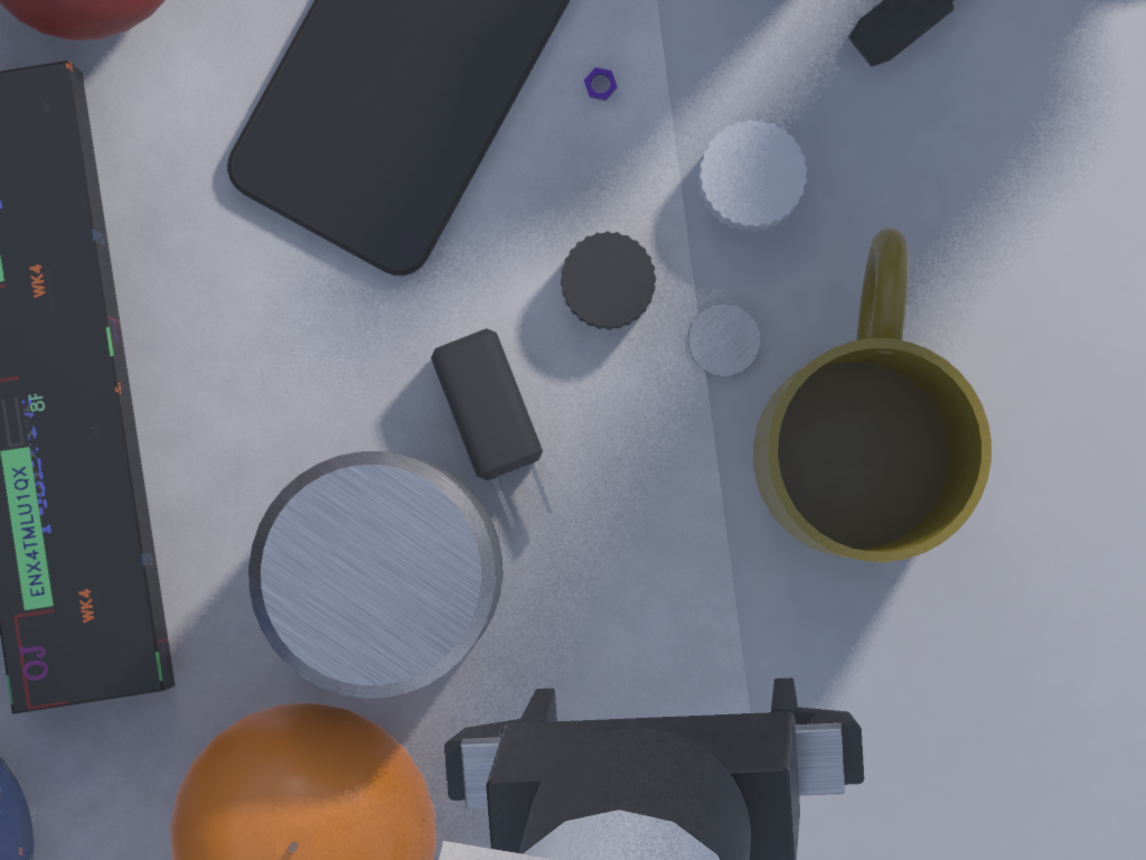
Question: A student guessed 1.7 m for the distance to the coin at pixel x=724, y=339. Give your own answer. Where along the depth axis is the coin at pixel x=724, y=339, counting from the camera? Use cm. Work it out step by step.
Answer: Actual span ≈ 2.3 cm
Endpoints: (688, 339), (760, 339)
Span in pixels = 760 - 688 = 72 px
Focal length ≈ 4060 px
Distance from the camera = focal length * actual span / span in pixels = 4060 * 2.3 / 72 = 129.7 cm
